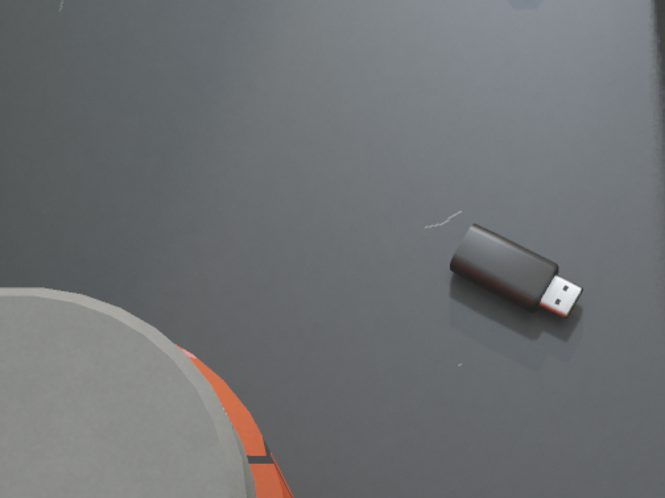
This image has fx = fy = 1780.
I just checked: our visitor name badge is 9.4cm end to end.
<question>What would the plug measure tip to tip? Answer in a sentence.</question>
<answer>It's about 2.8cm long.</answer>
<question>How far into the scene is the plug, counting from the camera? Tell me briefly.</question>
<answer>About 38.8cm from the camera.</answer>
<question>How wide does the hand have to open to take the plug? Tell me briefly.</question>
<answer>roughly 1.2cm</answer>
